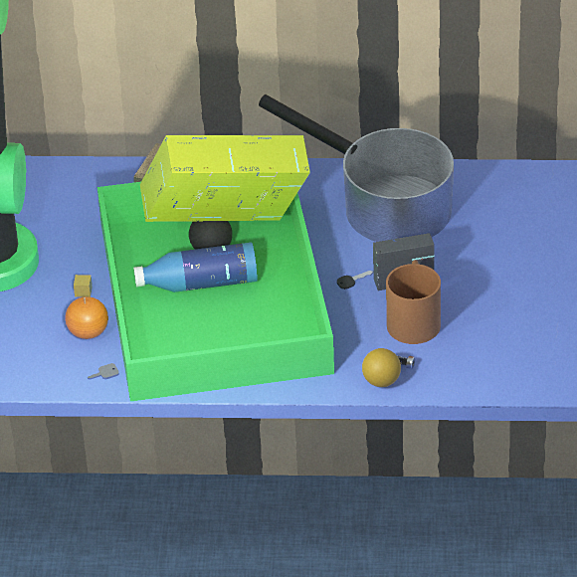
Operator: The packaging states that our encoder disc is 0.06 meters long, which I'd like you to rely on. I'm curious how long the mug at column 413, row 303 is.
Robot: 0.12 meters
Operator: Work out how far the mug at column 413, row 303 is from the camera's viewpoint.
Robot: 4.12 meters
